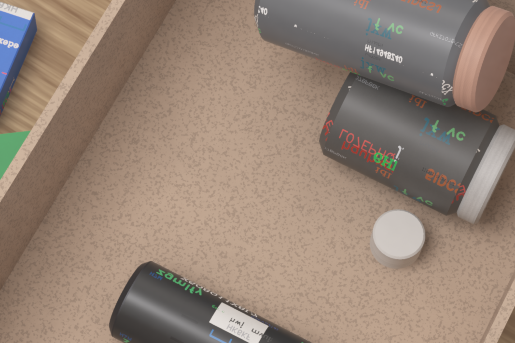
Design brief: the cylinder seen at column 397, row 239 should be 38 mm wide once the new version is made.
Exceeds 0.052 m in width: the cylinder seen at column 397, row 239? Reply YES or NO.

NO.

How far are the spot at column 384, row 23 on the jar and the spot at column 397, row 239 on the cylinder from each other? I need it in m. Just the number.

0.15

